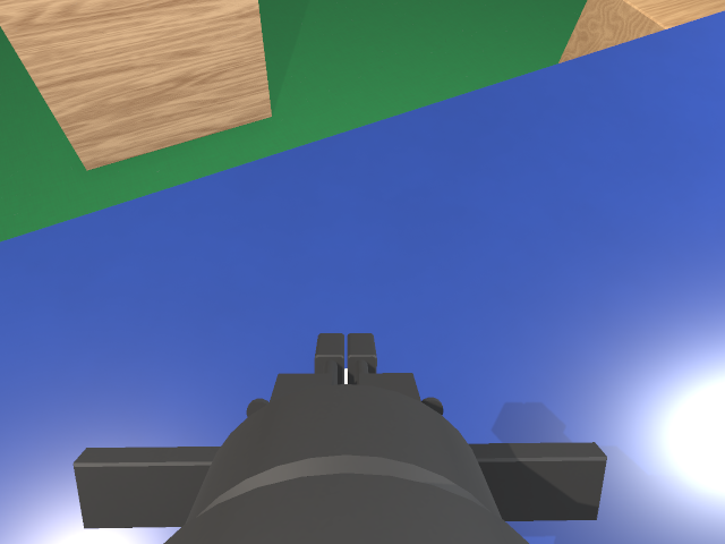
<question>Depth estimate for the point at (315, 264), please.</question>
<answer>Roughly 354 mm.</answer>
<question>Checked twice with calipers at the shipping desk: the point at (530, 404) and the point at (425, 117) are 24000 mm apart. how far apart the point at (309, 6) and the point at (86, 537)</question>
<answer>Roughly 2190 mm.</answer>
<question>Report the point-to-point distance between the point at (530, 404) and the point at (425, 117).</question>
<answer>I think there's been a mix-up: it looks like 285 mm, not 24000 mm.</answer>
